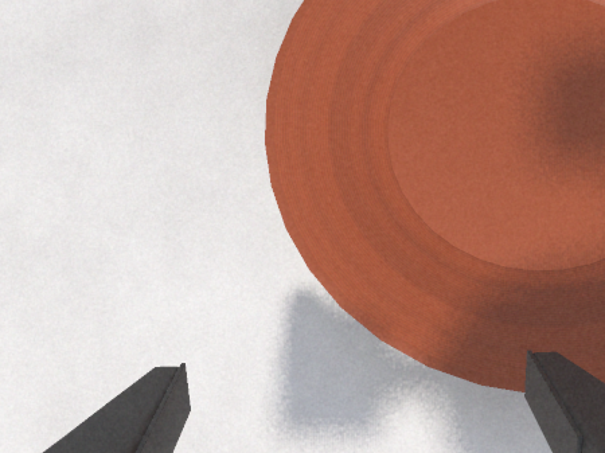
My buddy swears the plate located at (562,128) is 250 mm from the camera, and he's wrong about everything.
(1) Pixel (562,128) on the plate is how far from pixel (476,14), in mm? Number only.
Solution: 51
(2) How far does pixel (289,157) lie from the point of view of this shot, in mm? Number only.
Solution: 202
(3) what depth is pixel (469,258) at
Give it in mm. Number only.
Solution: 193
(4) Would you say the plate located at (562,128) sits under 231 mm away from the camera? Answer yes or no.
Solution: Yes
